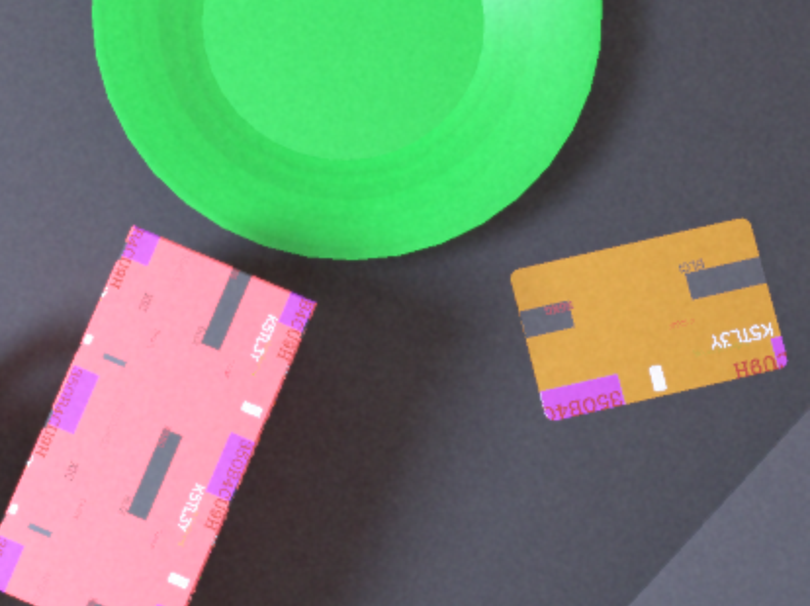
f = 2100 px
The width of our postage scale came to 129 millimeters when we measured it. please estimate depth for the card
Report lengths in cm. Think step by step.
Physical span ~ 5.3 cm
Edge pixels: (631, 245), (666, 393)
Apparent span = sqrt((666 - 631)**2 + (393 - 245)**2) = 152 px
Depth = focal length * physical span / apparent span = 2100 * 5.3 / 152 = 73.2 cm
